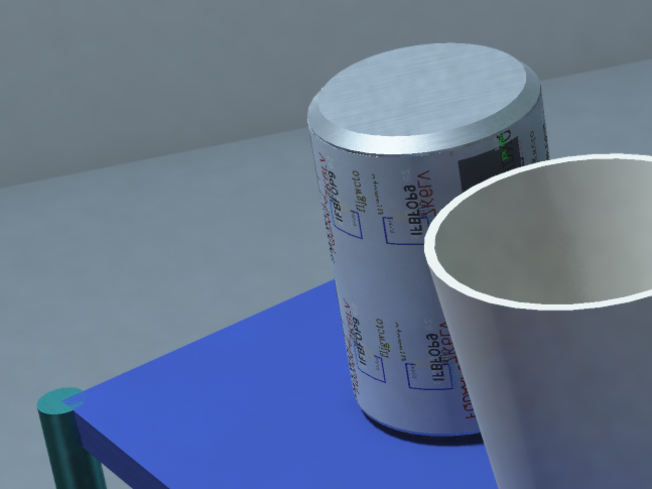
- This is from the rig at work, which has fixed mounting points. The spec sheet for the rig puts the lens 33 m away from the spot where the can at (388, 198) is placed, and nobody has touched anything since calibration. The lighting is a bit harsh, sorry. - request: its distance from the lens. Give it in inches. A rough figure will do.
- About 33 inches, going by the photo. Is 33 m a typo?
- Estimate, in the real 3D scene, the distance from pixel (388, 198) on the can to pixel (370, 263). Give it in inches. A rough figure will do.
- Close to 1 inch.
